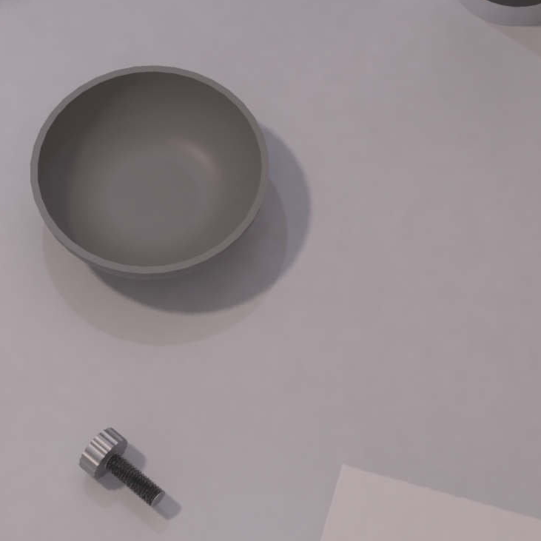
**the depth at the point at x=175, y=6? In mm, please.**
831 millimeters

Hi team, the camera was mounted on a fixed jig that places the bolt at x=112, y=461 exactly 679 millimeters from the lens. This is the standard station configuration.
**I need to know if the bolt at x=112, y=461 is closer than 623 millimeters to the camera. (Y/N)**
N

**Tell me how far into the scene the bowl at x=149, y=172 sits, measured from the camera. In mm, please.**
741 millimeters

